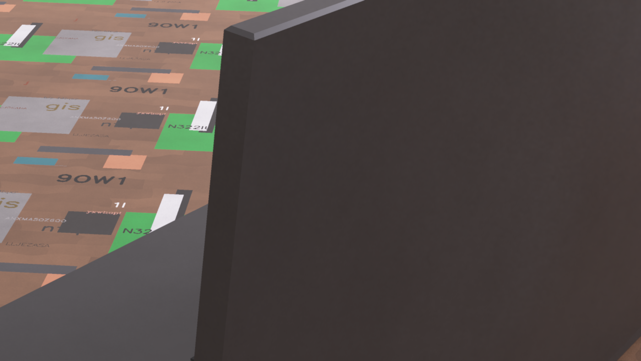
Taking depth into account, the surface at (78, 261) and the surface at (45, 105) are 0.245m apart.
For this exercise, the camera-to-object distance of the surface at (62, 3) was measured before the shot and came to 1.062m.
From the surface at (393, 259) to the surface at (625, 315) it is 0.239m.
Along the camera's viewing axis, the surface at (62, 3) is 1.062m out.
